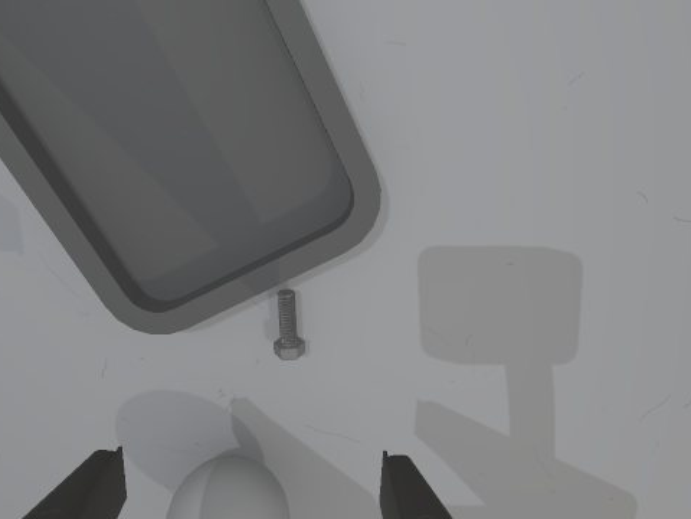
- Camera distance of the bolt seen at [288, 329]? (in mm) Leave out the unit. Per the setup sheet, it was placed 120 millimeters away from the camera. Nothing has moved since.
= 120
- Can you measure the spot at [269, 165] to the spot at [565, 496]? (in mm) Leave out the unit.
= 141
